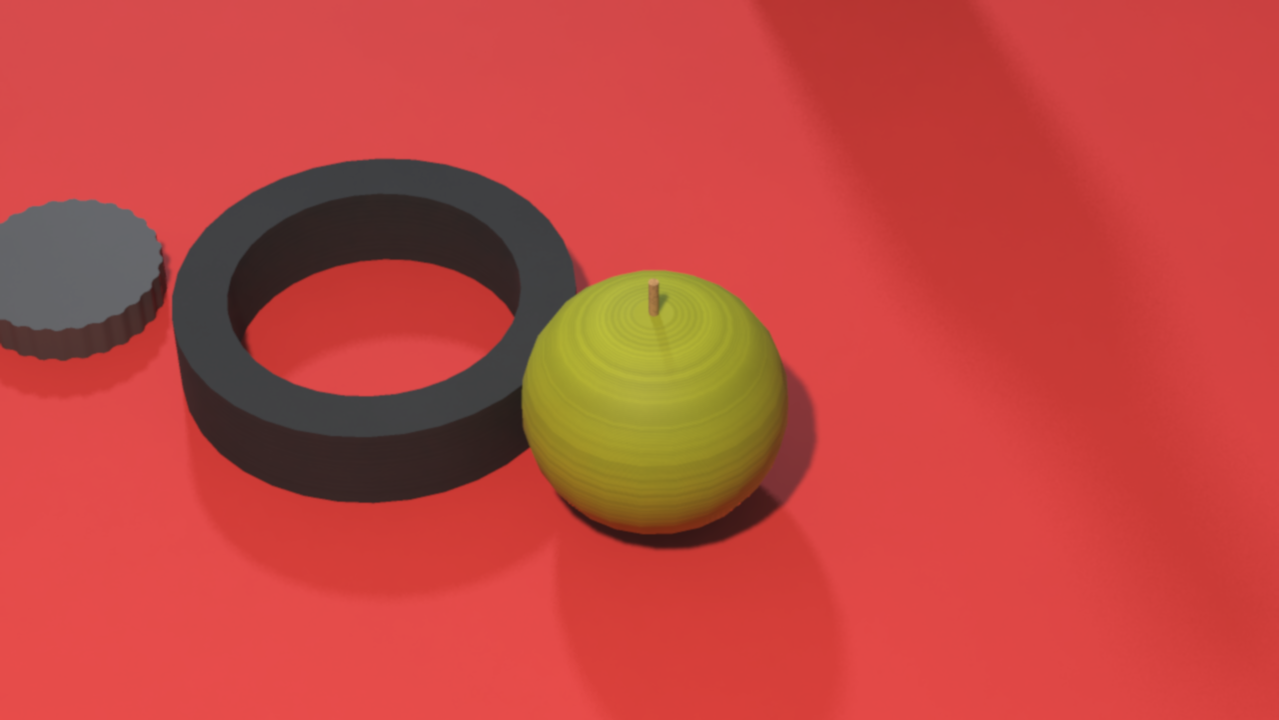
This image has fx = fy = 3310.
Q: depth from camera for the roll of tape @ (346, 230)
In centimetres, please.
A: 89.1
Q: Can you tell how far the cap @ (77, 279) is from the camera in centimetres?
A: 88
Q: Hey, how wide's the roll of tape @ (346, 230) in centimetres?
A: 9.4
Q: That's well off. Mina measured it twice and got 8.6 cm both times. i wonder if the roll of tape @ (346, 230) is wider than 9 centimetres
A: No
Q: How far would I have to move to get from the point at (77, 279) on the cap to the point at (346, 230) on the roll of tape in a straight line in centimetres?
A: 6.6
